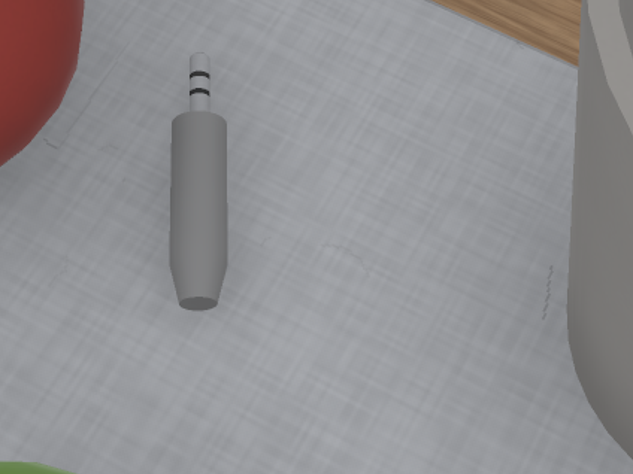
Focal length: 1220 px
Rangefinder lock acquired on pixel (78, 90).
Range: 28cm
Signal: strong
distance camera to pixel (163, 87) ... 28cm.
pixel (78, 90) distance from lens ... 28cm.
